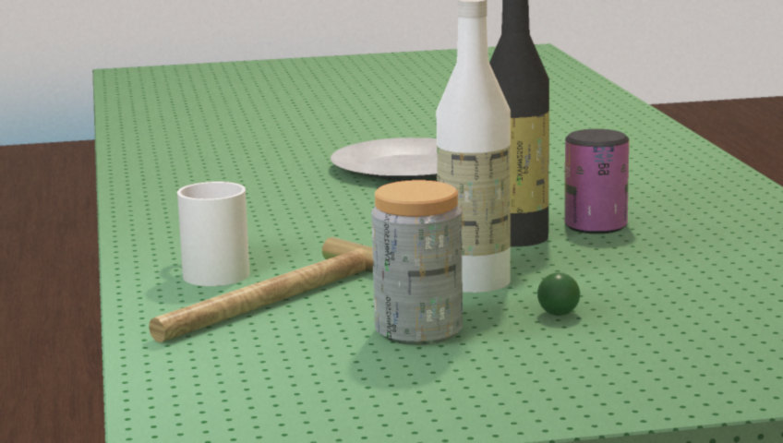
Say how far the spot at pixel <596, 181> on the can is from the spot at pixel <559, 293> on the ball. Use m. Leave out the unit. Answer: 0.3
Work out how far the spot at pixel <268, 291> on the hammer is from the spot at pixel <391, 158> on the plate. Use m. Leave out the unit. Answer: 0.61
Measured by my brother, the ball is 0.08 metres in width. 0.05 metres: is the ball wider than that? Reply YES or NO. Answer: YES
